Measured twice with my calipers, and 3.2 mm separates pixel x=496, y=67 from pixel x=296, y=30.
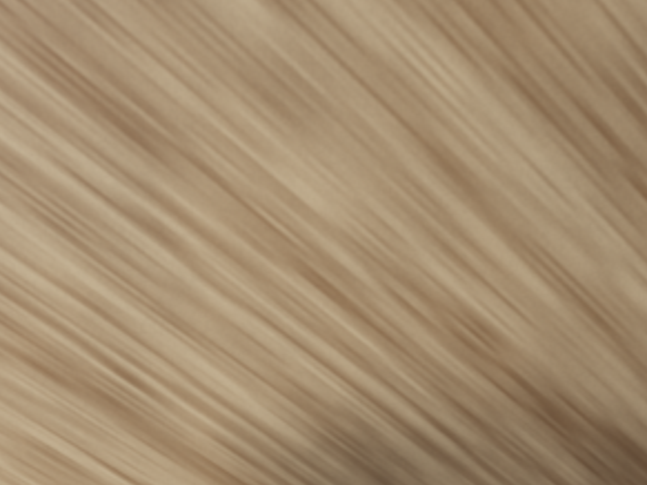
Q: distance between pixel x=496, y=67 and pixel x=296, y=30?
About 3.2cm, going by the photo. Is 3.2 mm a typo?
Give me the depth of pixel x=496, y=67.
13.1cm.
